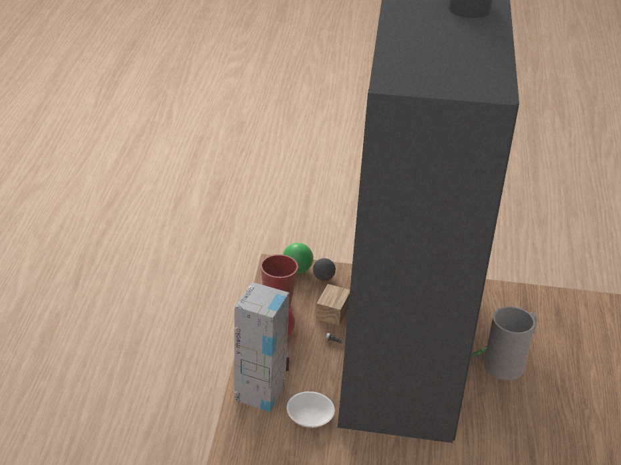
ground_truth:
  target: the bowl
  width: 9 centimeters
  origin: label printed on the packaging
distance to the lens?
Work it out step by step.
Real span ≈ 9.0 cm (given)
Endpoints: (286, 409), (334, 409)
Apparent span = 334 - 286 = 48 px
Focal length ≈ 1040 px
Distance from the camera = focal length · real span / apparent span = 1040 · 9.0 / 48 = 195.0 cm
